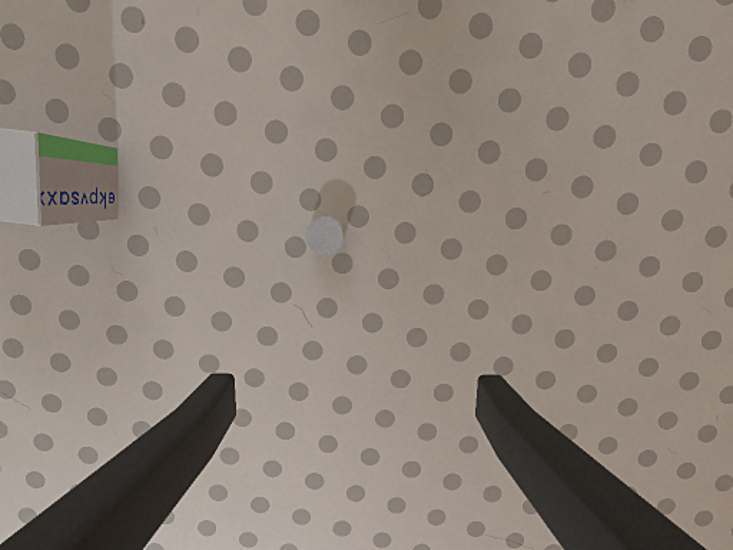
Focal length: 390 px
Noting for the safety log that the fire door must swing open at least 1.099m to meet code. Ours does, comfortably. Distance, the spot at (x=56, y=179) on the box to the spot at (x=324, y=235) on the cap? 0.126m
